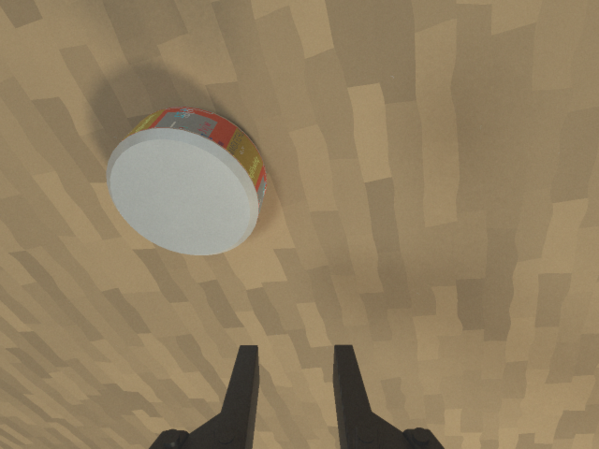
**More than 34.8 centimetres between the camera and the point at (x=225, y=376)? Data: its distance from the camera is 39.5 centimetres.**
yes

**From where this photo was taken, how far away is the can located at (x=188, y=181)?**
20.7 centimetres from the camera.

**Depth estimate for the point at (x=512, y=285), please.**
27.7 centimetres from the camera.

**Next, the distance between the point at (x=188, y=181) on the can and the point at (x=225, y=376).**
I get 25.7 centimetres.

